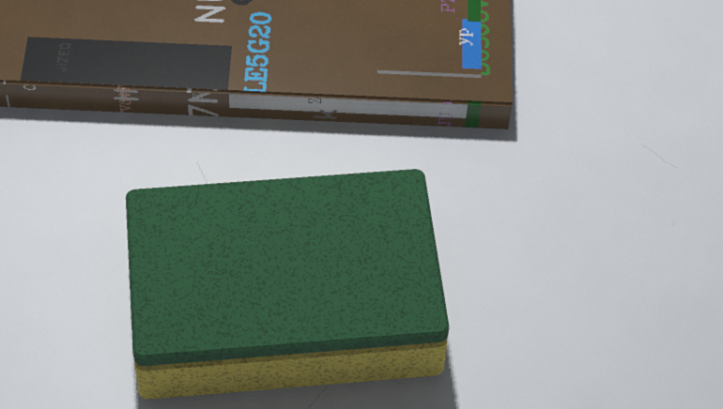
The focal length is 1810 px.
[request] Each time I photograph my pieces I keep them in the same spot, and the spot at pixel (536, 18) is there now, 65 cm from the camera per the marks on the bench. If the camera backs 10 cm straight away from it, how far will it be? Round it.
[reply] Going by the figure you gave, it's 75 cm.
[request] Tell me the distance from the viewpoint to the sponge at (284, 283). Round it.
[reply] That's 55 cm.
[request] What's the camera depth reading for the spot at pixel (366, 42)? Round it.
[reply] It's 62 cm away.
